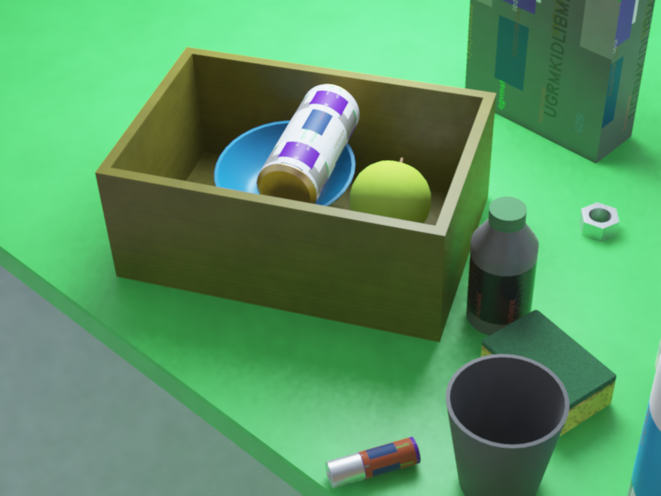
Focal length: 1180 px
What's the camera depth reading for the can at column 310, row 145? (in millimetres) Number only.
988
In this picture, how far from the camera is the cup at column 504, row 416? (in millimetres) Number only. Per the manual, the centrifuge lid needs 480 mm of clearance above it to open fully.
888
